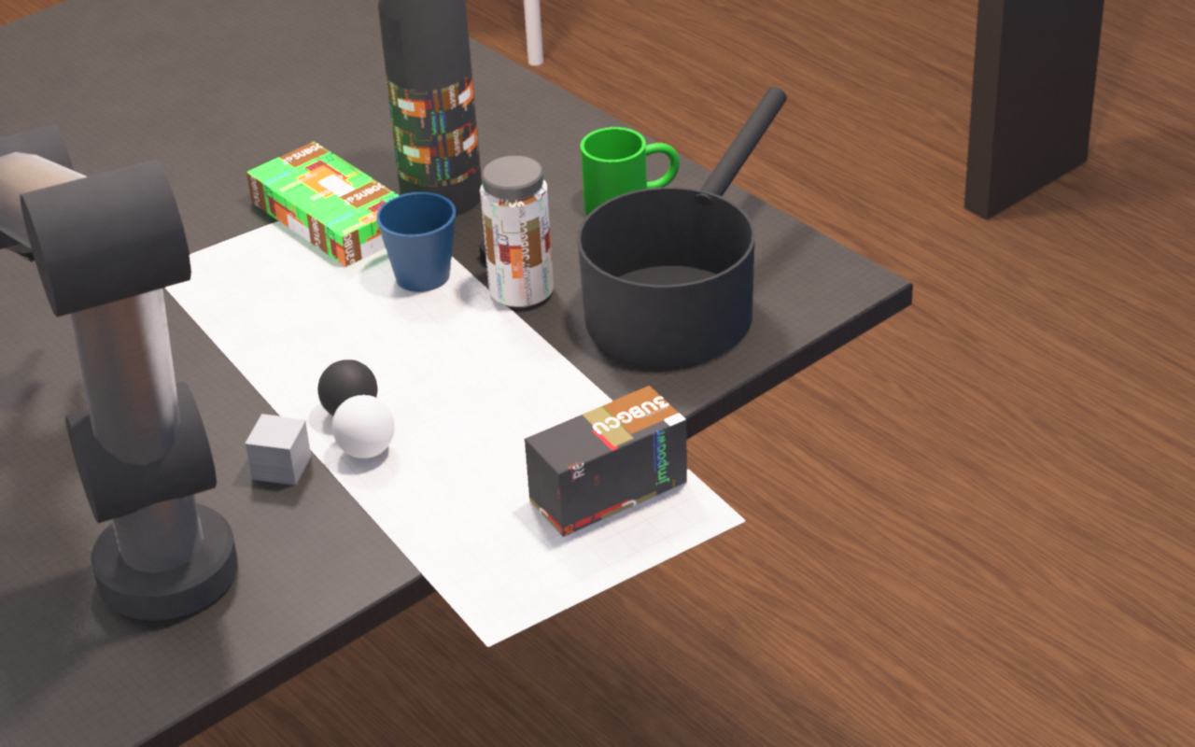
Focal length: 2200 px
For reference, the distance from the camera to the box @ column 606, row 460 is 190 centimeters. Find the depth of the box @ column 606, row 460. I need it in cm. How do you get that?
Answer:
Depth ~ 190.0 cm (as stated)
Answer: 190.0 cm
